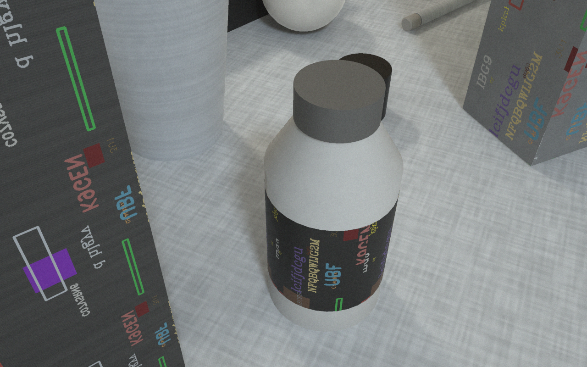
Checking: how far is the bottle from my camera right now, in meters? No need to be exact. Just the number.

0.18

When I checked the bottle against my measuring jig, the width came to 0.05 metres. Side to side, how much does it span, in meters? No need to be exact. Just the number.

0.05

